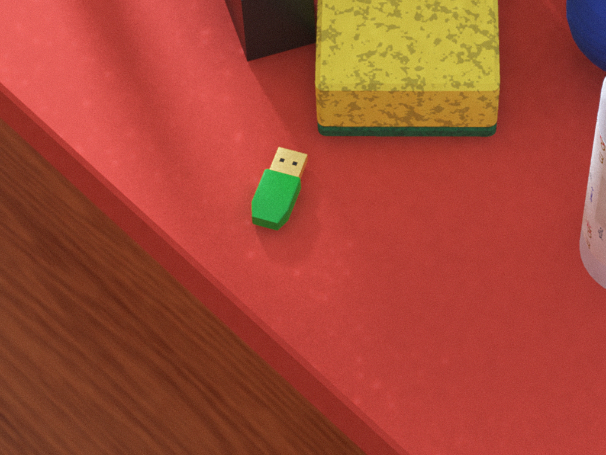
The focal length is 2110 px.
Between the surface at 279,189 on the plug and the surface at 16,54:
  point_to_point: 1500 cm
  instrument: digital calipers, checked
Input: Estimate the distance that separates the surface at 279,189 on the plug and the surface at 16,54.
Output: I think there's been a mix-up: it looks like 13.1 cm, not 1500 cm.
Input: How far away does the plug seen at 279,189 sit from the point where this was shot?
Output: About 81.5 cm.
